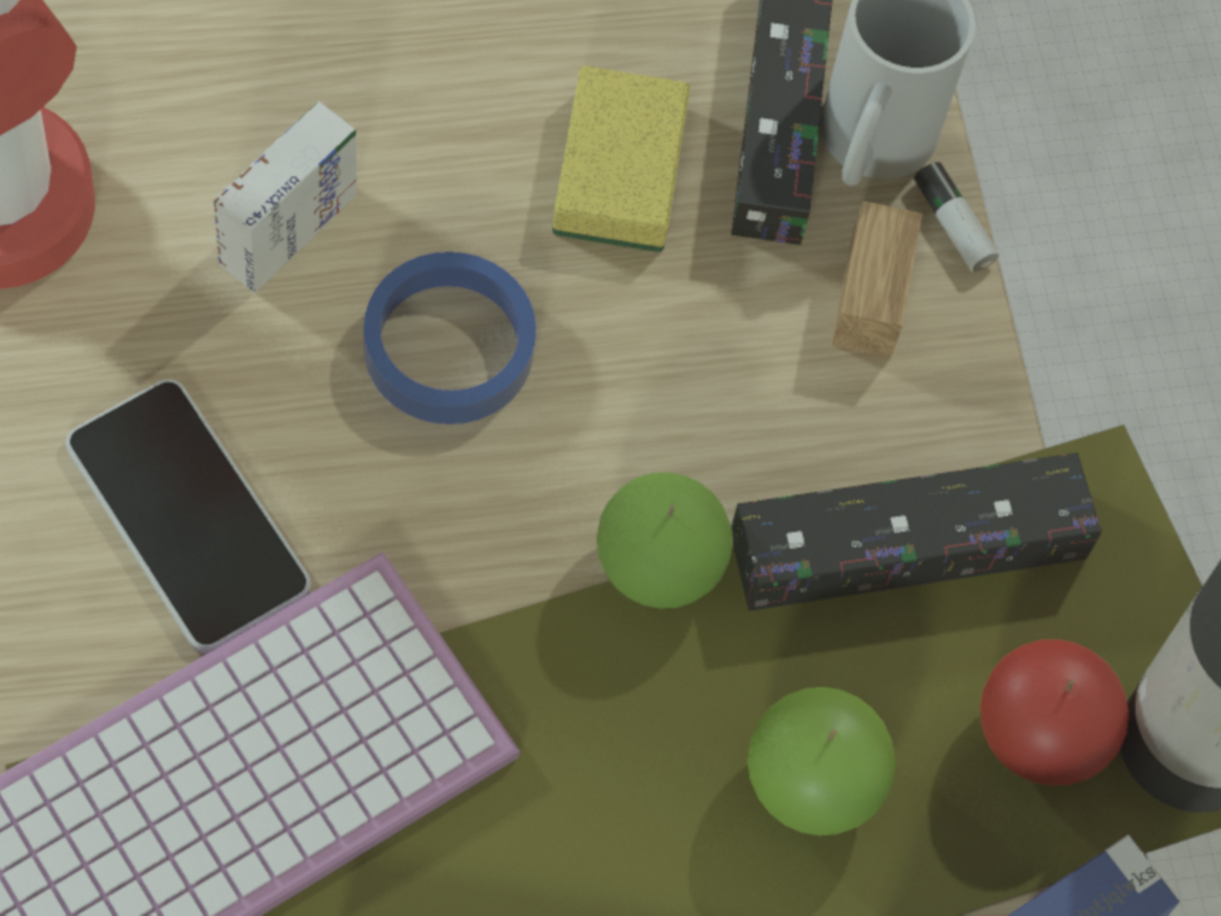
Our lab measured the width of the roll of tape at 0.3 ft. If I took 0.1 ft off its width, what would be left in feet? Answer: That comes to 0.2 ft.
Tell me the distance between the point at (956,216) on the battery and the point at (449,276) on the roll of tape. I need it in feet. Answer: I get 0.9 ft.
